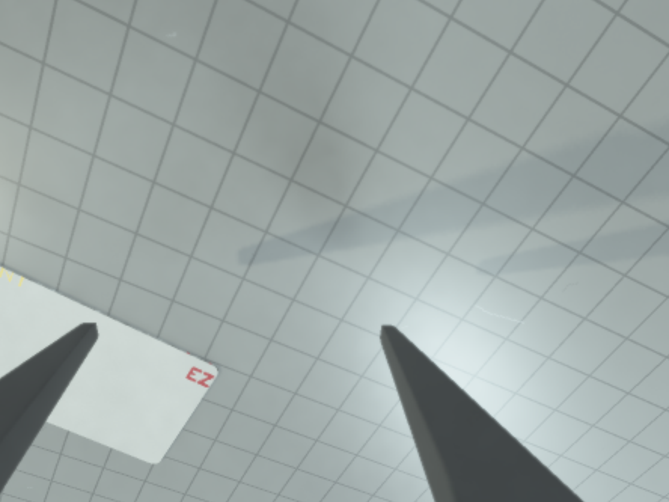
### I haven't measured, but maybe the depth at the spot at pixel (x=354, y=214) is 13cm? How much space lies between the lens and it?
11.3cm

